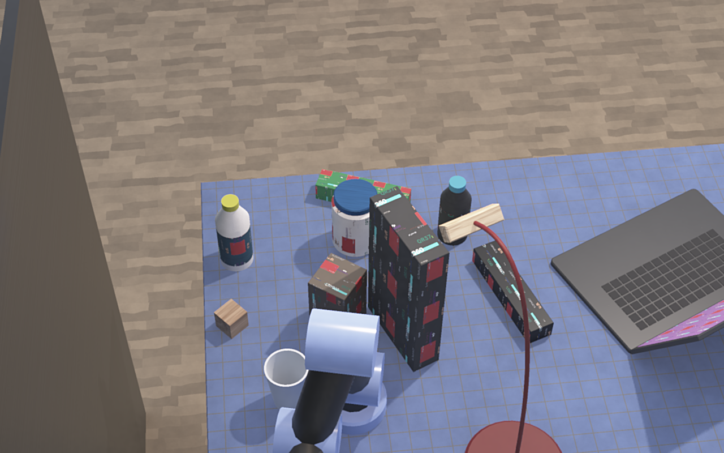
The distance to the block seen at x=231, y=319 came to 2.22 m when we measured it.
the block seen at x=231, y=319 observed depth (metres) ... 2.22
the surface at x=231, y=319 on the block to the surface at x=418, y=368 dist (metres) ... 0.36
